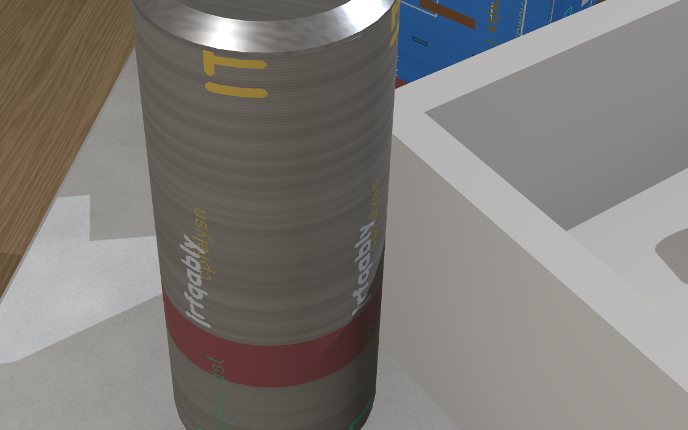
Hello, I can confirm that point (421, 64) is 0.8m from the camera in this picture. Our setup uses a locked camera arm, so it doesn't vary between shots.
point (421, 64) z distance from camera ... 0.8m.
